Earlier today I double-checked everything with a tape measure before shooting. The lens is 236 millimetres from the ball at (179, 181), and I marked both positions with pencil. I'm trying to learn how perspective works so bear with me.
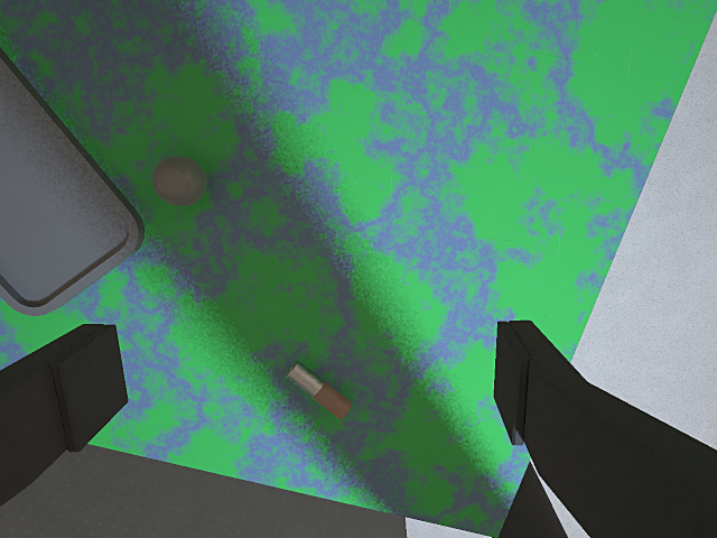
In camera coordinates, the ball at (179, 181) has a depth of 236 millimetres.
